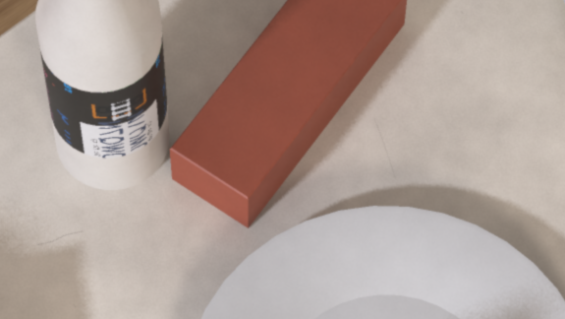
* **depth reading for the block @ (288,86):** 1.3 m
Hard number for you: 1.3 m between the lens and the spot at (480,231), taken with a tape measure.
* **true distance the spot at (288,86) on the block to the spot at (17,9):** 0.9 m
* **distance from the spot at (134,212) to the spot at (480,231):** 0.2 m
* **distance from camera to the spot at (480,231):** 1.3 m
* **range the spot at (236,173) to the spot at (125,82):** 0.1 m
